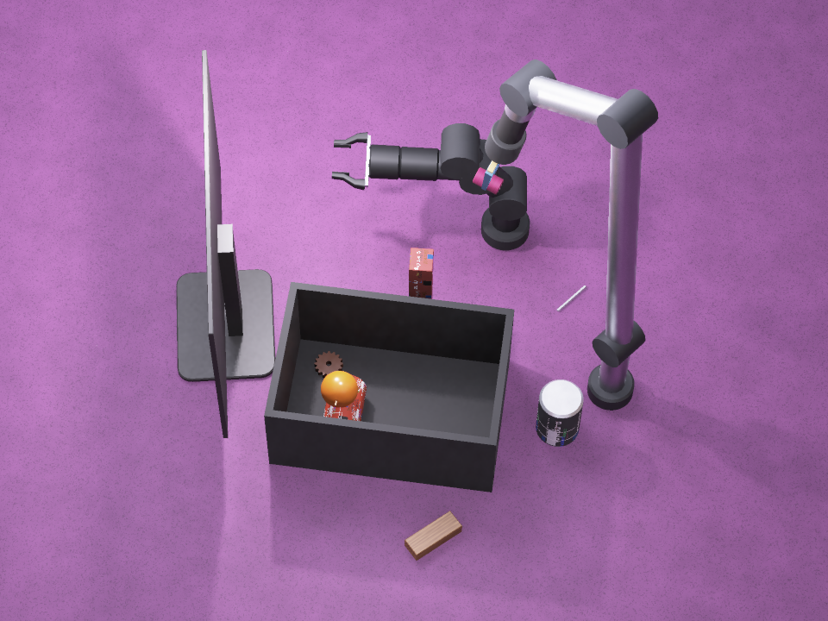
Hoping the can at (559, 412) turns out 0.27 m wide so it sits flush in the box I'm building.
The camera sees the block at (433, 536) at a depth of 3.51 m.
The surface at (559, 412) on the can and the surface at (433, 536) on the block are 0.29 m apart.
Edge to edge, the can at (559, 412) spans 0.07 m.
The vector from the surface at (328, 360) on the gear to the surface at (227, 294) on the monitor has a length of 0.22 m.
